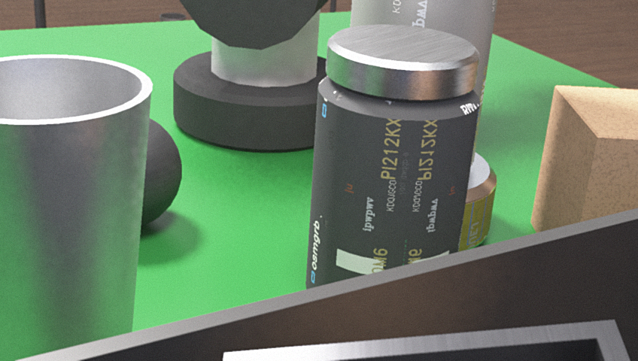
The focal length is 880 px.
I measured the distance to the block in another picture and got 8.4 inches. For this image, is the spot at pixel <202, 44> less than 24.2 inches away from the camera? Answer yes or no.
No

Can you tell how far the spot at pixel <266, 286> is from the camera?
15.2 inches

